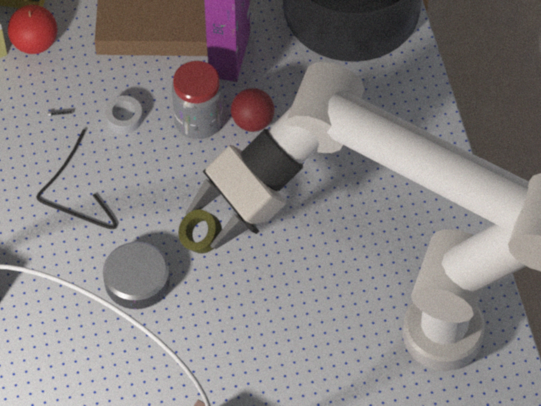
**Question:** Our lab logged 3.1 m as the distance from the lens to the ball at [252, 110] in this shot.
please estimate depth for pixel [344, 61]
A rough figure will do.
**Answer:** That's 3.2 m.

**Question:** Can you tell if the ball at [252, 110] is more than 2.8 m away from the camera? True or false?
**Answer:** true

